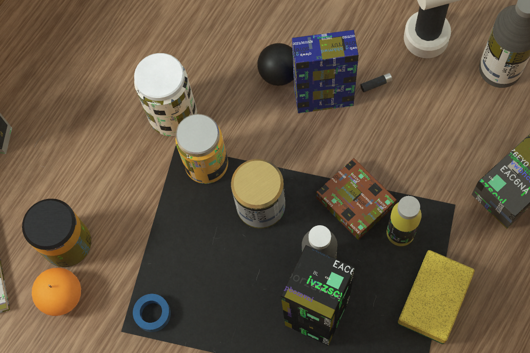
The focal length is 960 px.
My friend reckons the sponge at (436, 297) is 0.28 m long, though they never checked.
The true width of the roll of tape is 0.05 m.
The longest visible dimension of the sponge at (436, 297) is 0.12 m.
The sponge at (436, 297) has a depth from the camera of 1.36 m.
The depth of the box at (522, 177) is 1.4 m.
